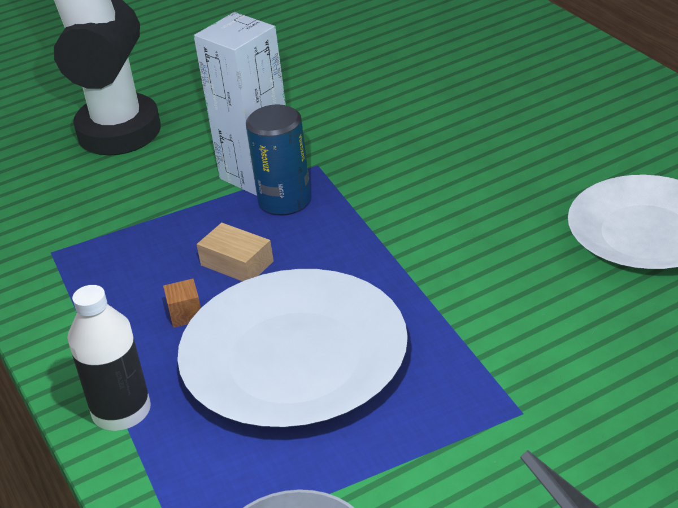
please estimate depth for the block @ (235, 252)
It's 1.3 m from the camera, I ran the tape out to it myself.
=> It's 1.3 m away.
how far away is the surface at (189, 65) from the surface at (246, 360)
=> 0.64 m
